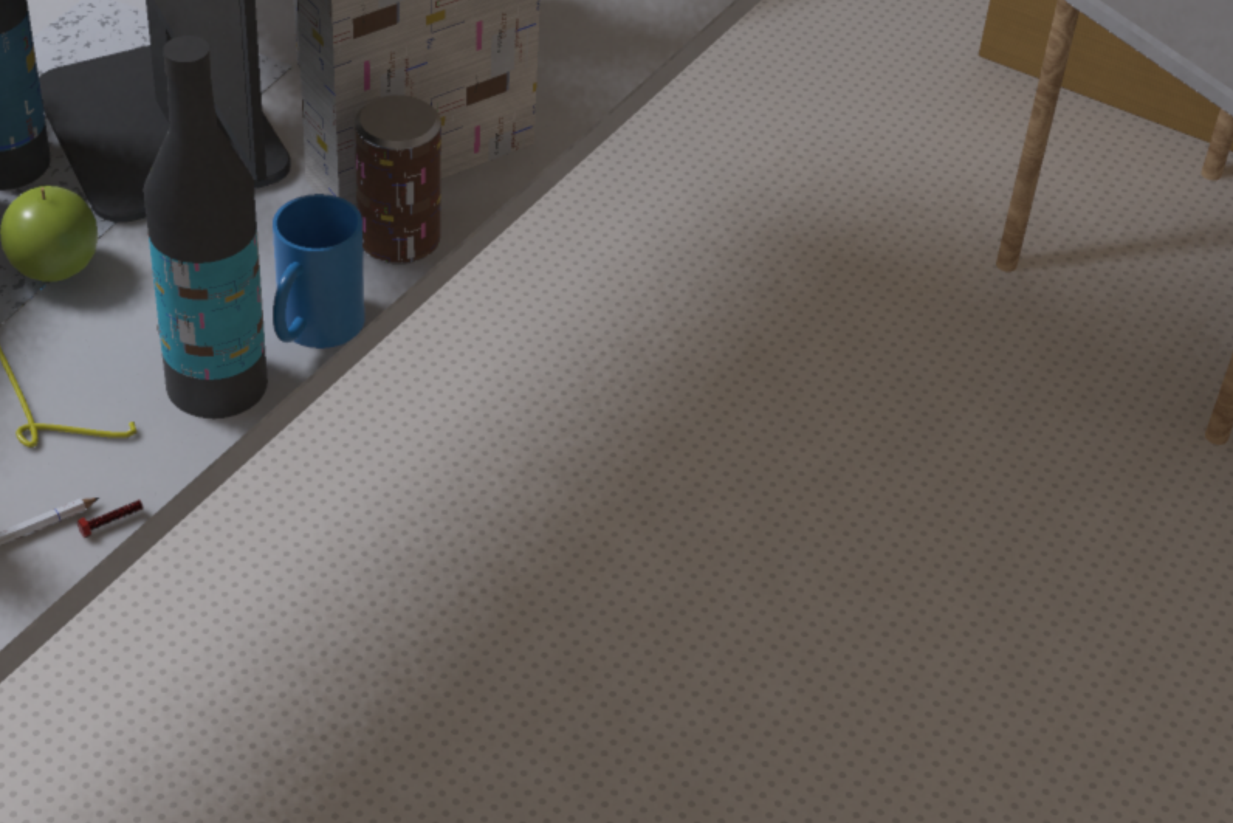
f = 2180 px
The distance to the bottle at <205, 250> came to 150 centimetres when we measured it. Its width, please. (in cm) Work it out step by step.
Distance = 150.0 cm (from the question)
Edge pixels: (149, 230), (256, 223)
Size in pixels = sqrt((256 - 149)**2 + (230 - 223)**2) = 107 px
Real size = distance * size in pixels / focal length = 150.0 * 107 / 2180 = 7.4 cm
